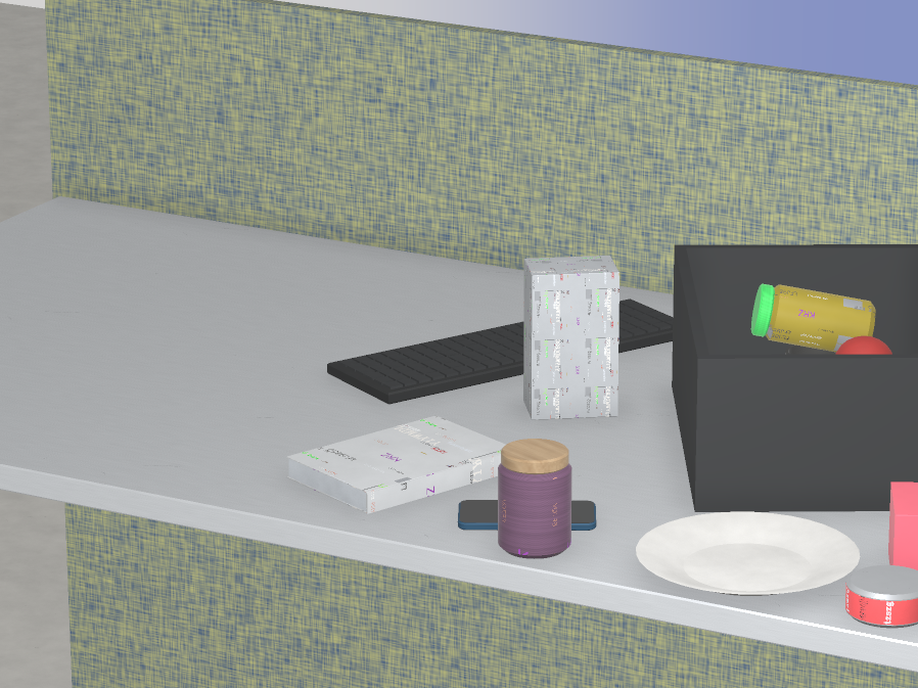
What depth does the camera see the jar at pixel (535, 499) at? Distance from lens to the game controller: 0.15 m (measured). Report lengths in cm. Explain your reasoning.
True size ≈ 12.1 cm
Endpoints: (535, 439), (535, 558)
Size in pixels = 558 - 439 = 119 px
Focal length ≈ 3780 px
Distance from the camera = focal length · true size / size in pixels = 3780 · 12.1 / 119 = 384.4 cm
